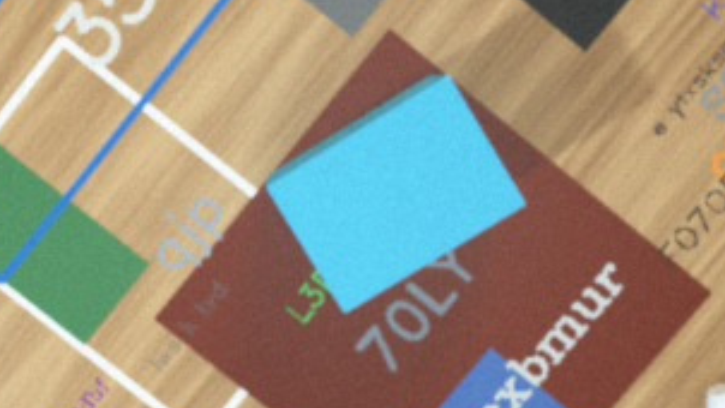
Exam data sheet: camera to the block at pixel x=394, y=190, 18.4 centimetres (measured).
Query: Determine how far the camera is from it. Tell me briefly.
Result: Depth: 18.4 centimetres.
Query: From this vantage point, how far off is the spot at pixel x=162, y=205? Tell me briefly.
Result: It's 20.4 centimetres away.
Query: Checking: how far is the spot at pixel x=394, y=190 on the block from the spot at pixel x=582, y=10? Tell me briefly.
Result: It comes to 5.7 centimetres.
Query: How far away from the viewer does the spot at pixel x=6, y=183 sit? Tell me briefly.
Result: That's 20.1 centimetres.
